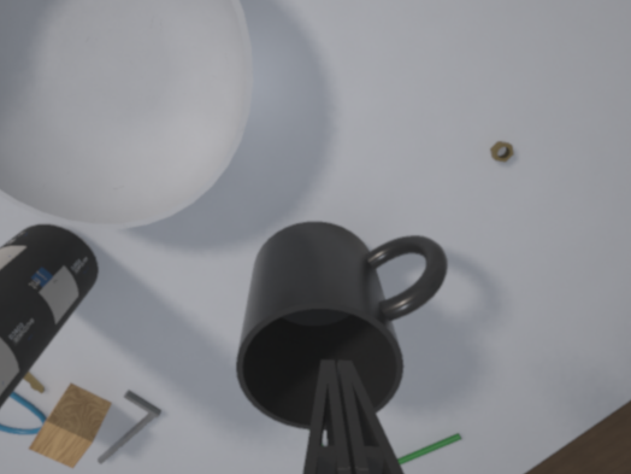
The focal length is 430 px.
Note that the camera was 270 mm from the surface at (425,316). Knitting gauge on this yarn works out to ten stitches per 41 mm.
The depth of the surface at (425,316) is 270 mm.
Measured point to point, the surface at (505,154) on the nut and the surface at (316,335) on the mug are 141 mm apart.
